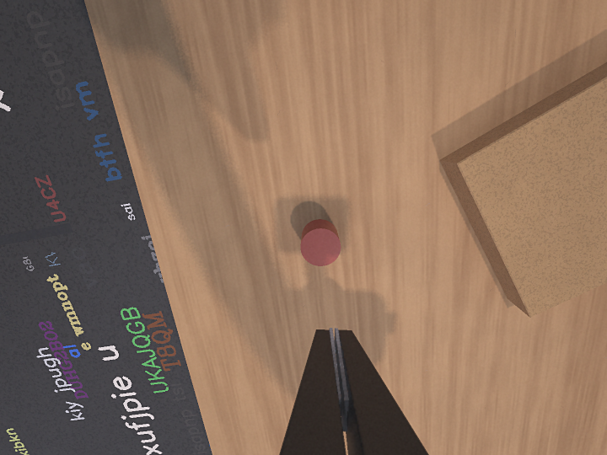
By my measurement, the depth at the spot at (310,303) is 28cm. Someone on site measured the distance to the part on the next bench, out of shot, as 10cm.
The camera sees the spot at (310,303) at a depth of 28cm.
